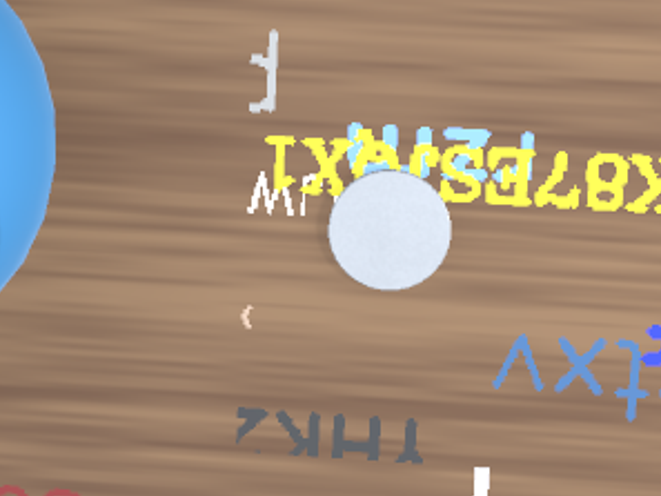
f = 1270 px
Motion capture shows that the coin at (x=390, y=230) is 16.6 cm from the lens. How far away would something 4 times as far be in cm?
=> 66.4
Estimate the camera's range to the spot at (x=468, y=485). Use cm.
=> 17.5
